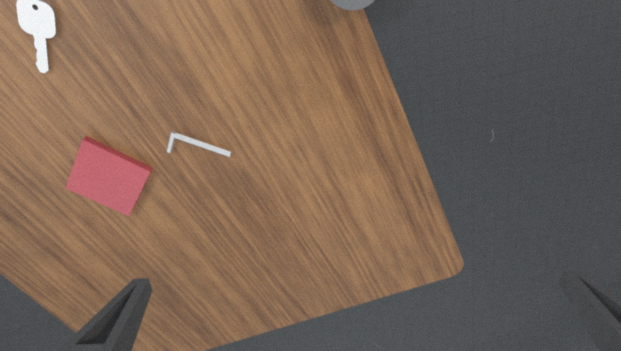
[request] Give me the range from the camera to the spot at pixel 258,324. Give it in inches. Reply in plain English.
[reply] The distance between the lens and the spot at pixel 258,324 is 17.4 inches.
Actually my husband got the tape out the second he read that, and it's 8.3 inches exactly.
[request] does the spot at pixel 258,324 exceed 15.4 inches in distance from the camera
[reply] no
